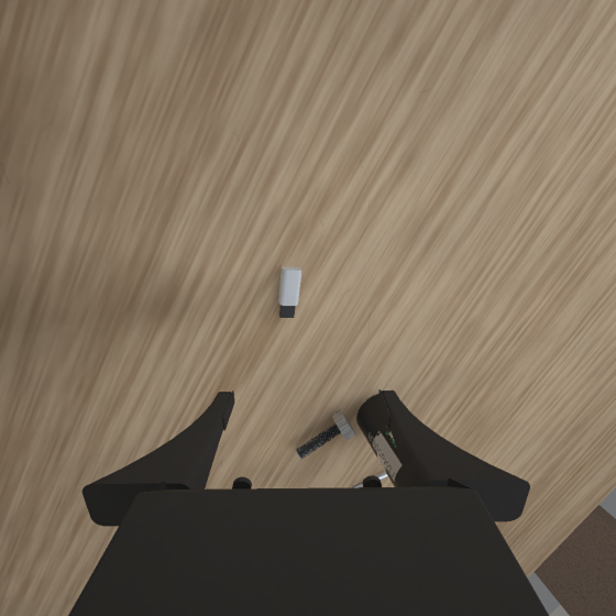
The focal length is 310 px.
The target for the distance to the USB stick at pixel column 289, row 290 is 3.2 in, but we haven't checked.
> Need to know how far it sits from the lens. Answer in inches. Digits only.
9.7
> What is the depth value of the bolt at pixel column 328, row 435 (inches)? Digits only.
12.2
